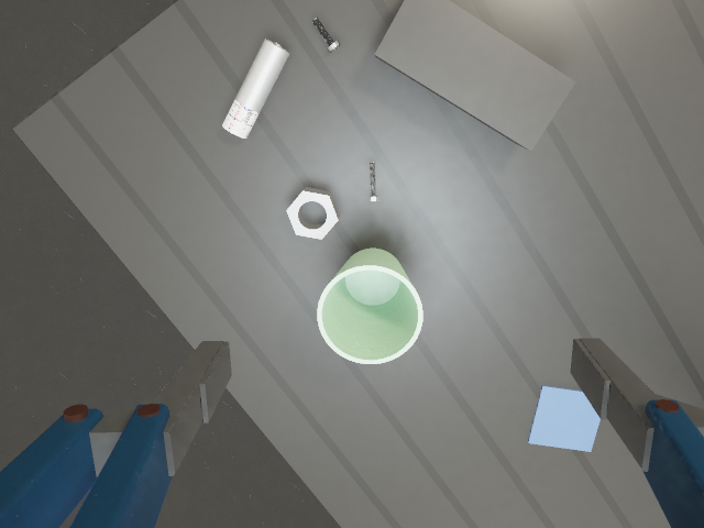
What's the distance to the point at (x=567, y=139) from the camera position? The depth is 16.5 in.
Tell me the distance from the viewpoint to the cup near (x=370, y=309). It's about 17.9 in away.
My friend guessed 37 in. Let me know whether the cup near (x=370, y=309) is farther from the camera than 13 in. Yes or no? yes
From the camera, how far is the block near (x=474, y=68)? I'd say 14.5 in.
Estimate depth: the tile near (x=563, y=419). 18.9 in, roughly.
